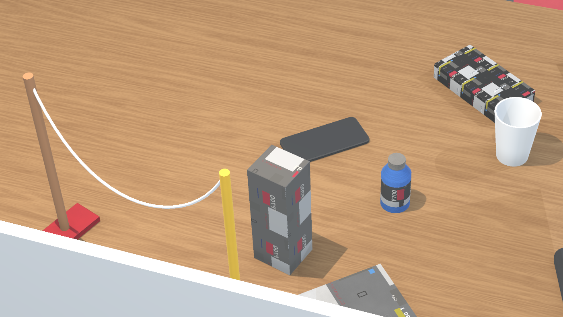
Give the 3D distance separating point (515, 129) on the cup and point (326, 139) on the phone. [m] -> Approx. 0.35 m
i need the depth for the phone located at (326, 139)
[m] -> Approx. 2.18 m
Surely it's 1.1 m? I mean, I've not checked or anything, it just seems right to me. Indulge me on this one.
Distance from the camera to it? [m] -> Approx. 2.18 m
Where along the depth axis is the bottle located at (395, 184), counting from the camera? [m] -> Approx. 2.01 m
